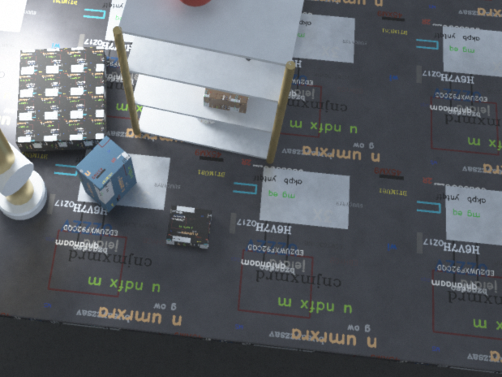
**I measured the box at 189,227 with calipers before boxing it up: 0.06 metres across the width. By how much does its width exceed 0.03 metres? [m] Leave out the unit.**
0.03

